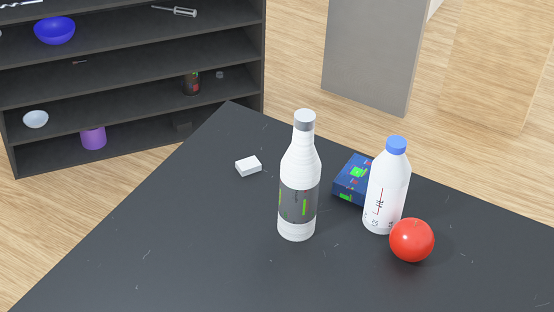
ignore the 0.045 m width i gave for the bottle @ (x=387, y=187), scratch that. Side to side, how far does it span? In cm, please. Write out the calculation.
Depth ≈ 103.5 cm
Edges: (368, 180), (407, 188)
Size in pixels = √((407 - 368)² + (188 - 180)²) = 40 px
Focal length ≈ 680 px
True size = depth · size in pixels / focal length = 103.5 · 40 / 680 = 6.1 cm
